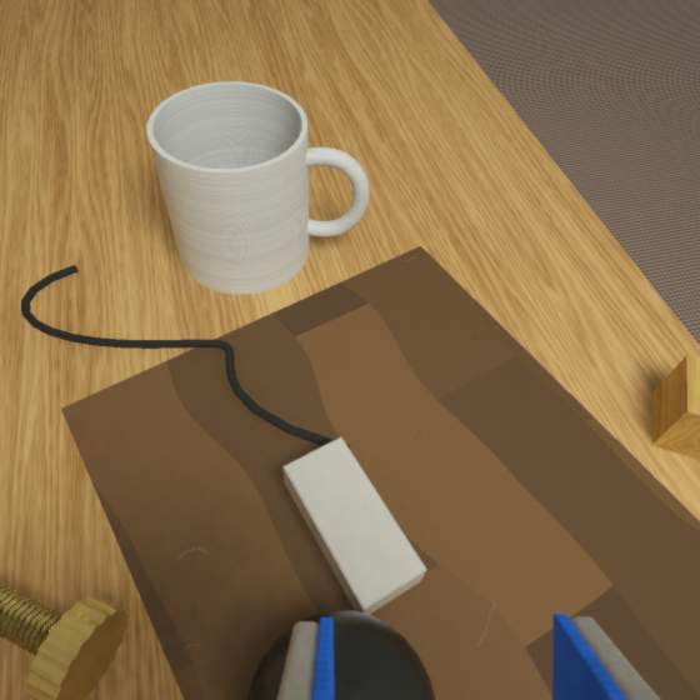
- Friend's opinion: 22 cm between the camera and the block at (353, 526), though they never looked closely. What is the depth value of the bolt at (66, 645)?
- 20.3 cm
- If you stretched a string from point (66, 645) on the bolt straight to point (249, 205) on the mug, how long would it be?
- 21.2 cm
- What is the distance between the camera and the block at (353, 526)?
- 24.9 cm
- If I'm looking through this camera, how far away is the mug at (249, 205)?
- 30 cm
